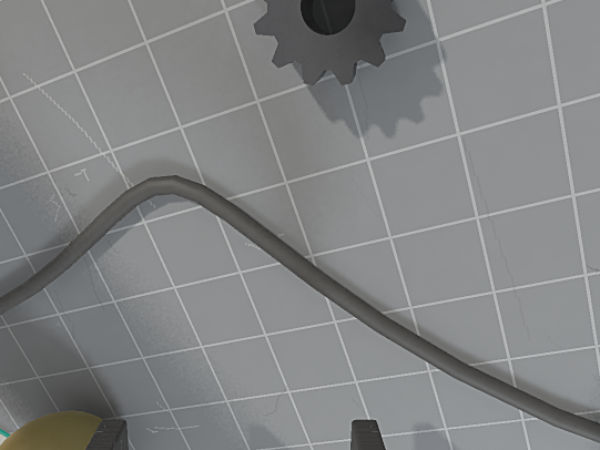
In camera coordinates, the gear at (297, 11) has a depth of 0.11 m.
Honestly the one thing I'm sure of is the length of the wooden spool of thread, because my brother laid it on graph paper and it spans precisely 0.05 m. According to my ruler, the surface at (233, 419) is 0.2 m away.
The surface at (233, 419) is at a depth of 0.2 m.
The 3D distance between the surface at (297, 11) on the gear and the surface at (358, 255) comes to 0.08 m.
